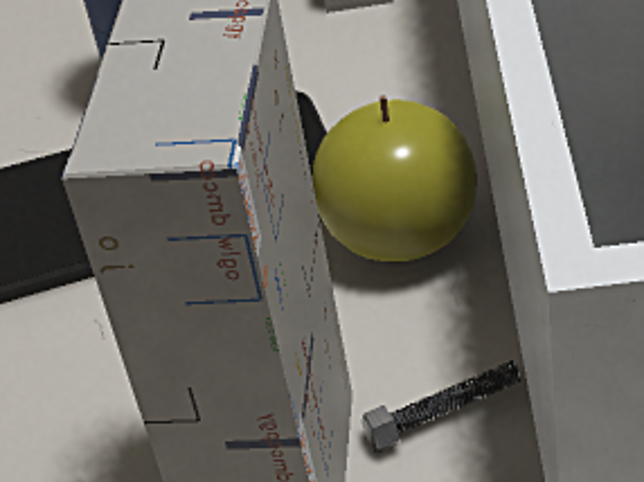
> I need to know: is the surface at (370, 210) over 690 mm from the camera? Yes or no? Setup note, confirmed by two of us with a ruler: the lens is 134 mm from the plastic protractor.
No.
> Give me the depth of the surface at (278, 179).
Around 370 mm.
